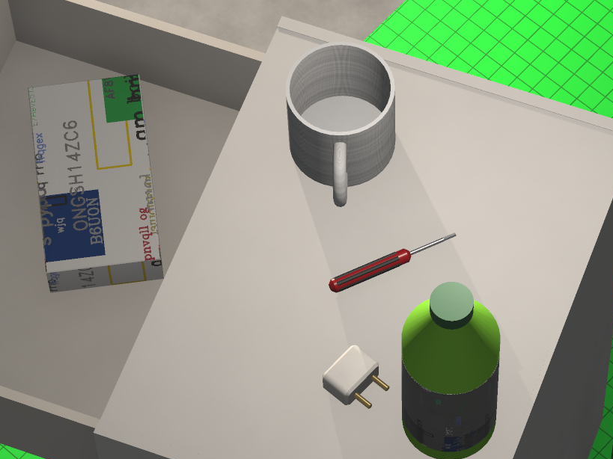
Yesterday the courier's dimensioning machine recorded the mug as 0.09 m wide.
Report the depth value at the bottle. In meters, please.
Approximately 2.49 m
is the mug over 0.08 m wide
Yep
